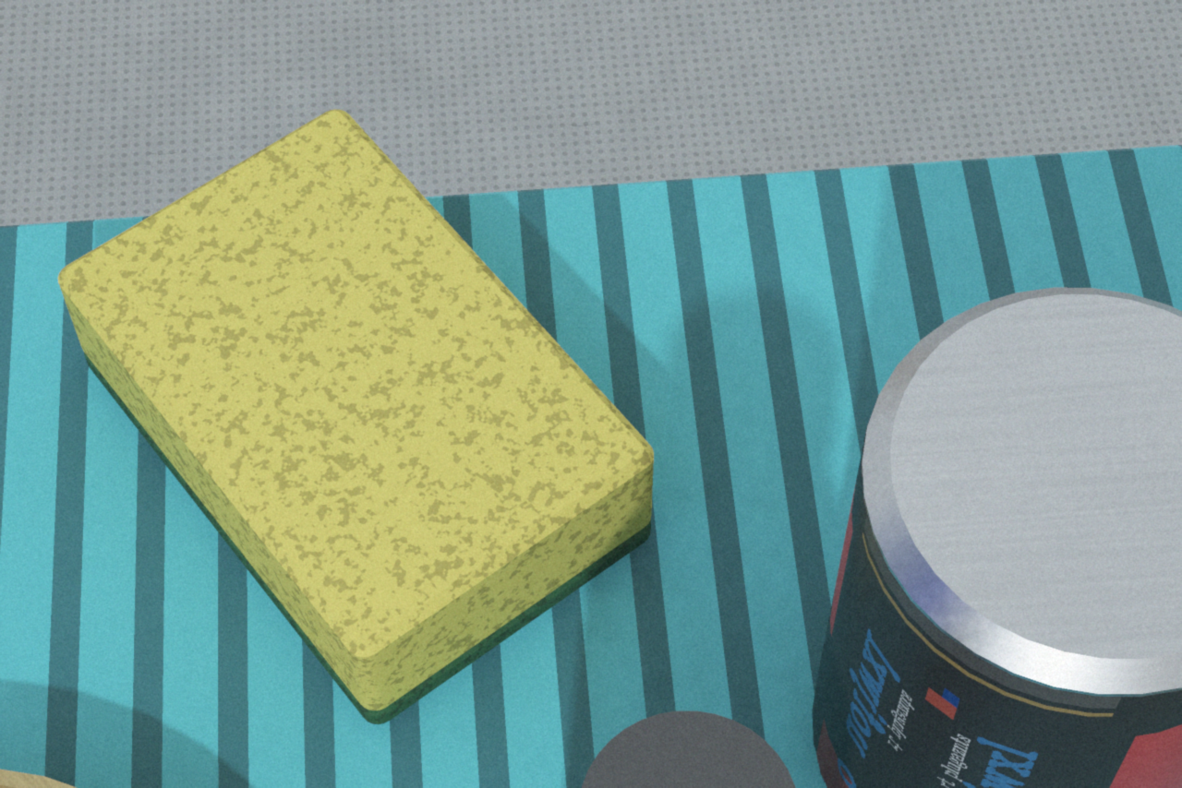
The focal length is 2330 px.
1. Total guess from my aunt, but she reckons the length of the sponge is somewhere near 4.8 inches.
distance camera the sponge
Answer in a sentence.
The depth of the sponge is 18.1 inches.
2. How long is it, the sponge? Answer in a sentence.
Along its longest axis, the sponge measures 4.5 inches.
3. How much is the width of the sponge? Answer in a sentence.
For the sponge, the width is 3.1 inches.
